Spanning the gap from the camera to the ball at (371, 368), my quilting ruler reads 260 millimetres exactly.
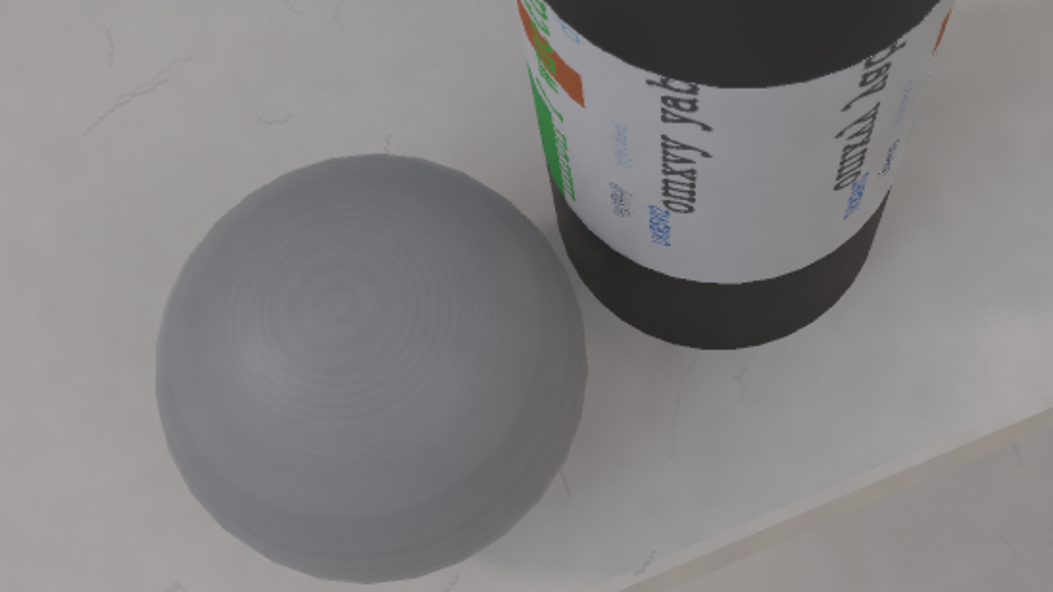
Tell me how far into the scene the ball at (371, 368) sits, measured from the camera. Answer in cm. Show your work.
Depth = 26.0 cm (given)
There's nothing to calculate: the depth is 26.0 cm.
